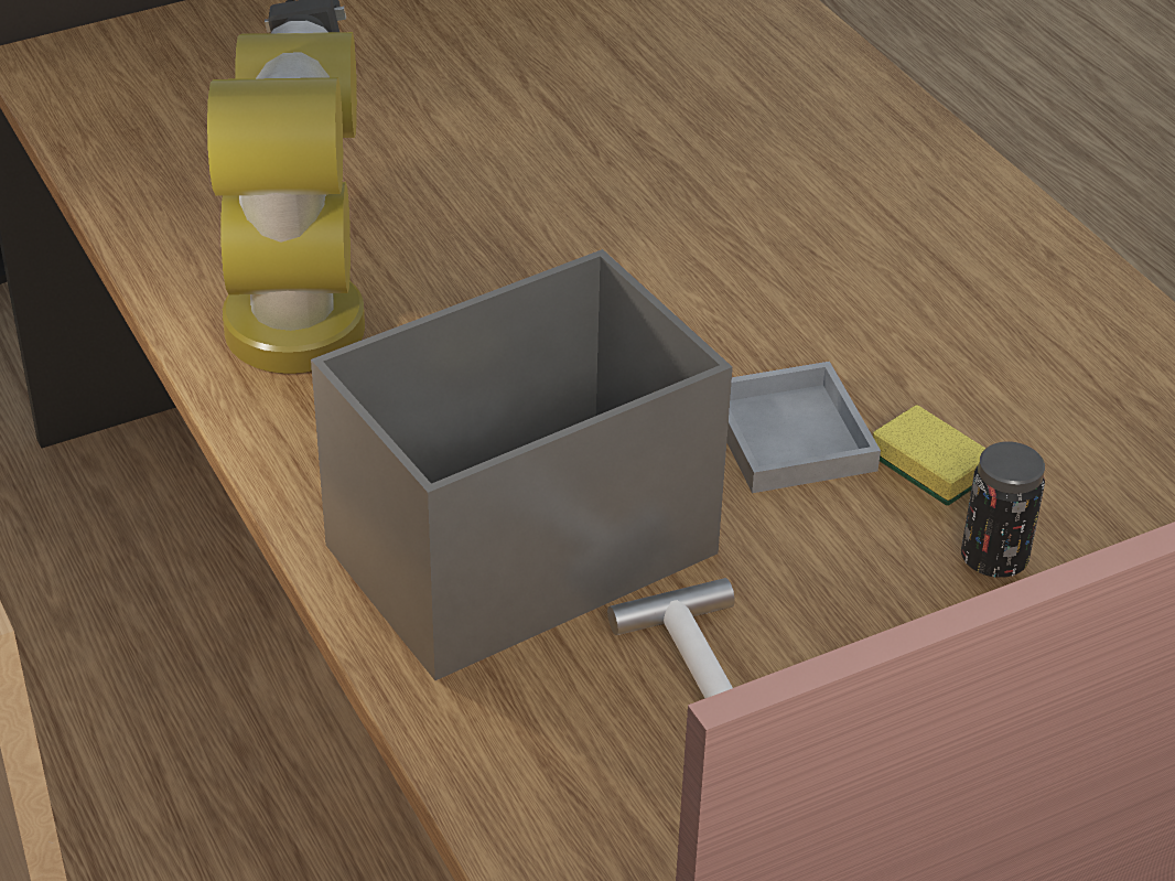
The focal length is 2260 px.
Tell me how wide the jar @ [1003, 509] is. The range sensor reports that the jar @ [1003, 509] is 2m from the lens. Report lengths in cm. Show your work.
Depth ≈ 200.0 cm (as stated)
Edge pixels: (969, 502), (1037, 516)
Apparent size = √((1037 − 969)² + (516 − 502)²) = 69 px
Real size = depth × apparent size / focal length = 200.0 × 69 / 2260 = 6.1 cm
